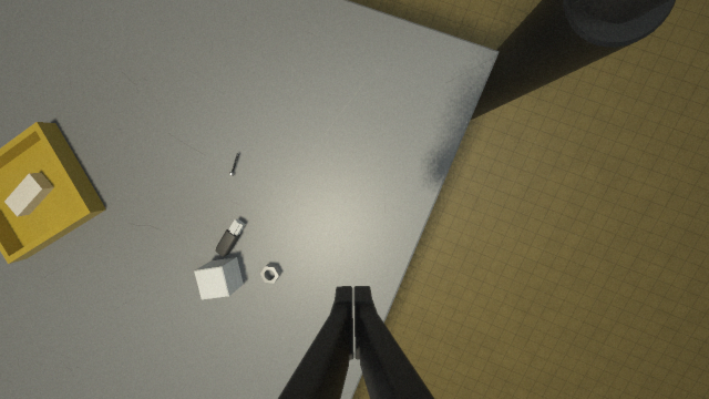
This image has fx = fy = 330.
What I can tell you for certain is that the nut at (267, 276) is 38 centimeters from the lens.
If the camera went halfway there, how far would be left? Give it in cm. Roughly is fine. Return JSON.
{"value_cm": 19}
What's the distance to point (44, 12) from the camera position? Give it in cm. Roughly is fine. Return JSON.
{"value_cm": 38}
